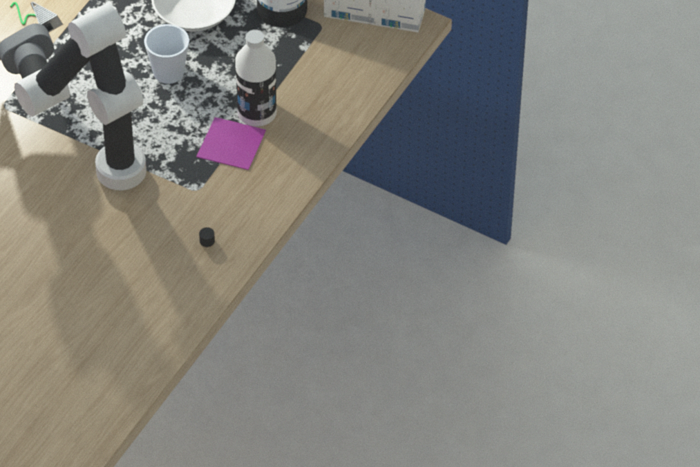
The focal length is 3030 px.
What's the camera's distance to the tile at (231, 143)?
about 508 cm

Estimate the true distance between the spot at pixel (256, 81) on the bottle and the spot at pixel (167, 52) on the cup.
about 23 cm

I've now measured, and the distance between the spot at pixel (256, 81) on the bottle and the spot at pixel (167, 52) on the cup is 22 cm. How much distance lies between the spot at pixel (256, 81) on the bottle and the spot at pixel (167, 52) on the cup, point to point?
22 cm

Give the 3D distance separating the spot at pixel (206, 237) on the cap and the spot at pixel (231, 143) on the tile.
about 21 cm

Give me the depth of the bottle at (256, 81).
about 473 cm

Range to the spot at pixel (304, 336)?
about 563 cm

